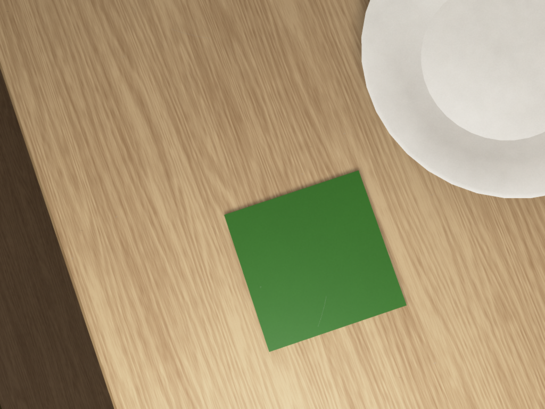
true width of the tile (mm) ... 94
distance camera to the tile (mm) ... 576
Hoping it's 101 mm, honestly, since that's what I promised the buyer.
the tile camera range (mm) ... 576
